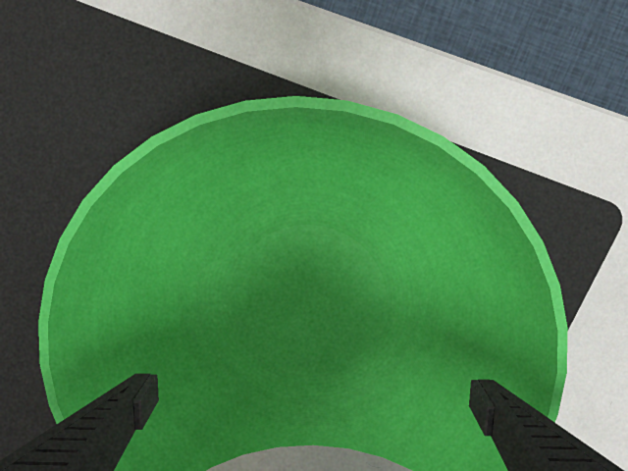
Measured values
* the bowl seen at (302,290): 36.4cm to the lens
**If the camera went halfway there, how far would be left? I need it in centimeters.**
18.2

